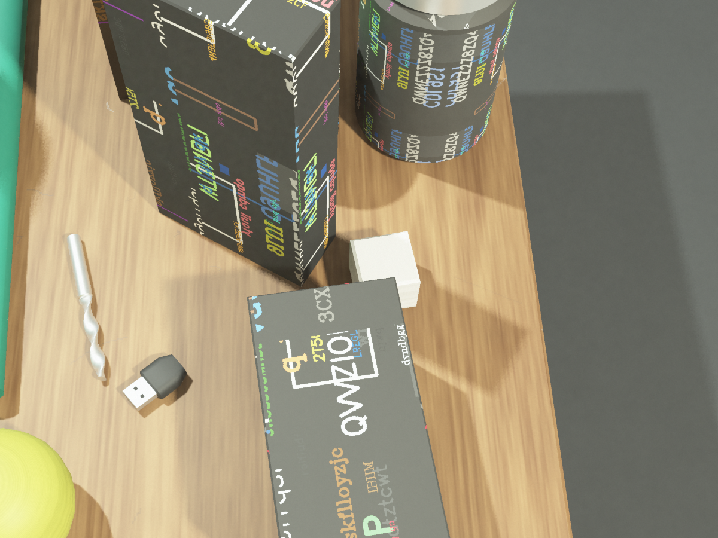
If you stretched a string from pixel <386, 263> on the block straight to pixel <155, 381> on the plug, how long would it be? 126 millimeters
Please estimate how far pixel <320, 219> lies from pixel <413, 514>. 165 millimeters
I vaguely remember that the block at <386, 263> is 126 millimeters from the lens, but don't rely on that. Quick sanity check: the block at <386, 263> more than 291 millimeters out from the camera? yes
